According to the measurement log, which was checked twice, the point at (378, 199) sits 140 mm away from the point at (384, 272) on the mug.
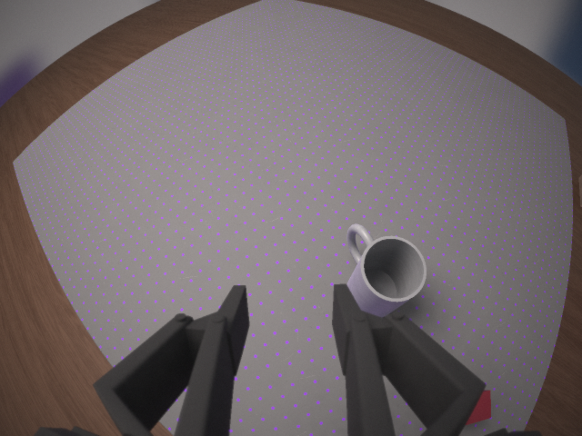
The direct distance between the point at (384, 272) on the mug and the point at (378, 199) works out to 140 mm.
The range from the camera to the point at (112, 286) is 418 mm.
